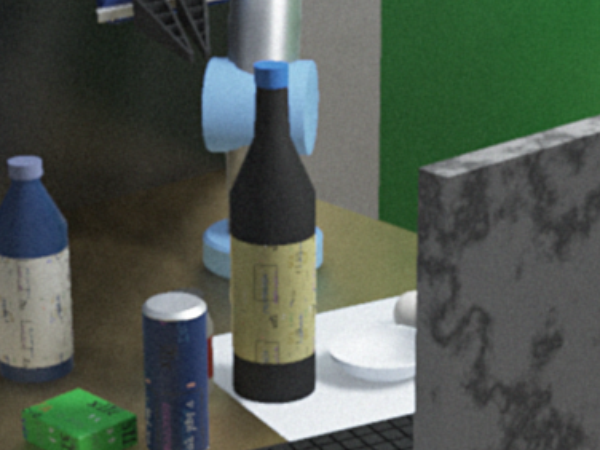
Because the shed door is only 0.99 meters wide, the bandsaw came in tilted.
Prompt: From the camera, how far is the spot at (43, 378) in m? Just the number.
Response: 1.69

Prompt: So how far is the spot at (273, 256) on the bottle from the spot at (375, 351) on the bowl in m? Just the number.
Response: 0.19

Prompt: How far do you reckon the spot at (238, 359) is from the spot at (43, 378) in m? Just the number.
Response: 0.19

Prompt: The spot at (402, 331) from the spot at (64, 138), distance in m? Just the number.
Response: 0.56

